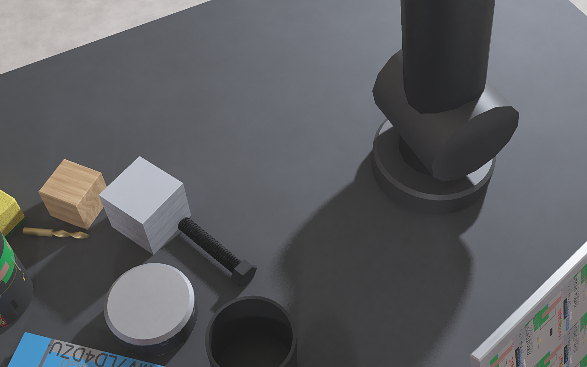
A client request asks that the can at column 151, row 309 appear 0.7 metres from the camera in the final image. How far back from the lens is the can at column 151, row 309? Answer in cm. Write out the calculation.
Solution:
Actual size ≈ 8.3 cm
Endpoints: (111, 331), (192, 287)
Size in the image = √((192 - 111)² + (331 - 287)²) = 92 px
Focal length ≈ 730 px
Depth = focal length × actual size / size in the image = 730 × 8.3 / 92 = 65.9 cm
